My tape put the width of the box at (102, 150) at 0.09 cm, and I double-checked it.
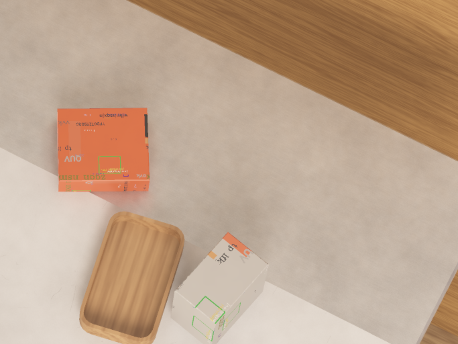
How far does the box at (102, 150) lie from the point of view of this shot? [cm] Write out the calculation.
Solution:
0.09 cm can't be right, so I'll go by the picture.
Actual size ≈ 8.5 cm
Edge pixels: (58, 150), (148, 149)
Size in the image = sqrt((148 - 58)^2 + (150 - 149)^2) = 90 px
Focal length ≈ 3240 px
Depth = focal length * actual size / size in the image = 3240 * 8.5 / 90 = 306.0 cm
